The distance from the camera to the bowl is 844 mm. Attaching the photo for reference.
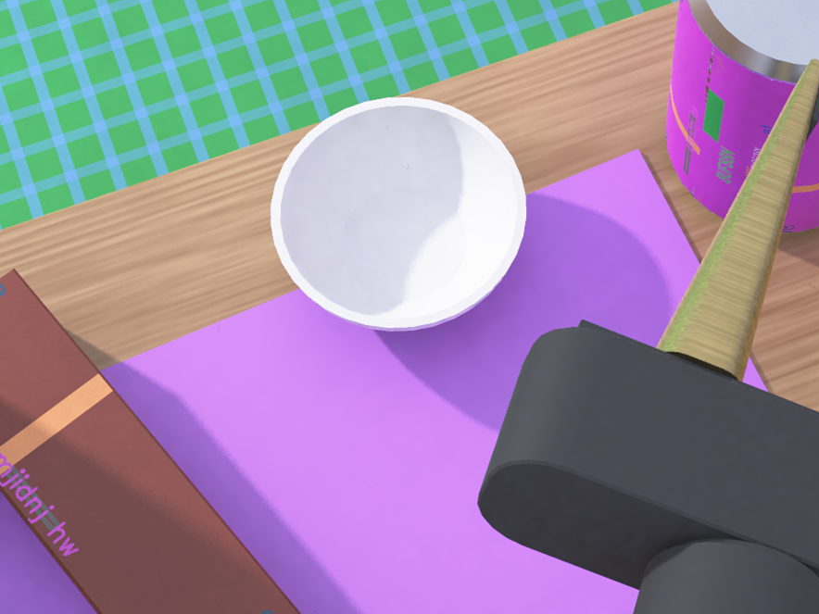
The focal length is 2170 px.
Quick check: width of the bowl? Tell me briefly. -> 95 mm wide.
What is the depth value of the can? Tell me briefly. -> 735 mm.
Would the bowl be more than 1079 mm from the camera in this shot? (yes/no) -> No.
